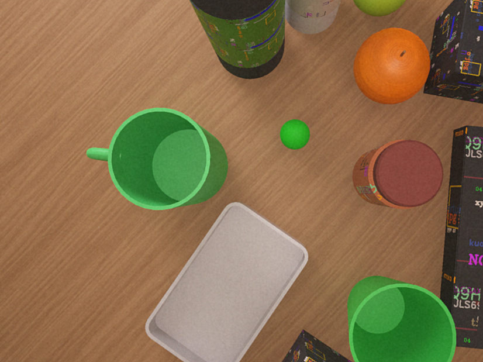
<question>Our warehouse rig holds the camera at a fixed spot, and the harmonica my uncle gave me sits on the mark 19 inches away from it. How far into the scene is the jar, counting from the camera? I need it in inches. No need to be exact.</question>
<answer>~13 inches</answer>
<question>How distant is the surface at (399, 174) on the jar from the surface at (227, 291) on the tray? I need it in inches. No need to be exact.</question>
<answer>~9 inches</answer>
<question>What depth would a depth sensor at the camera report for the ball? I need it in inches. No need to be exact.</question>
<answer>~15 inches</answer>
